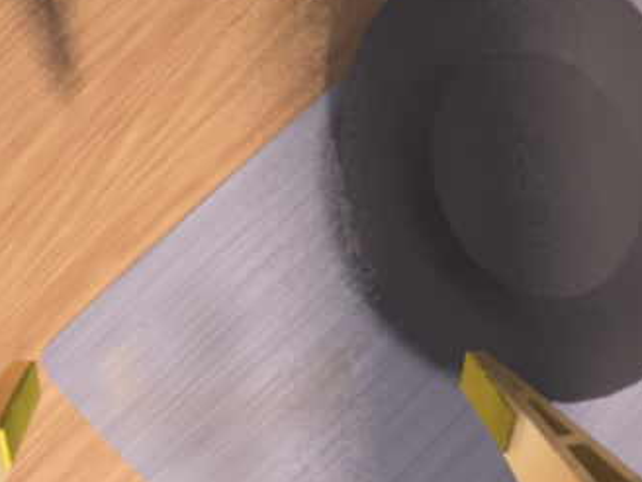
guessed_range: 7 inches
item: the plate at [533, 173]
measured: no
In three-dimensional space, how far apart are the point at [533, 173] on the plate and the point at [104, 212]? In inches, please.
6.7
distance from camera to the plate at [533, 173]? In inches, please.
9.7
